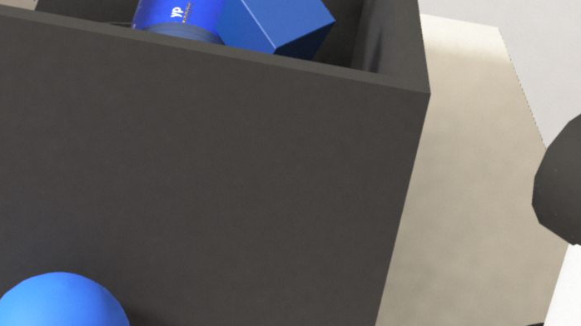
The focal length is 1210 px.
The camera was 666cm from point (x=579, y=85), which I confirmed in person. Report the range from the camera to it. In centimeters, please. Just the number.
666
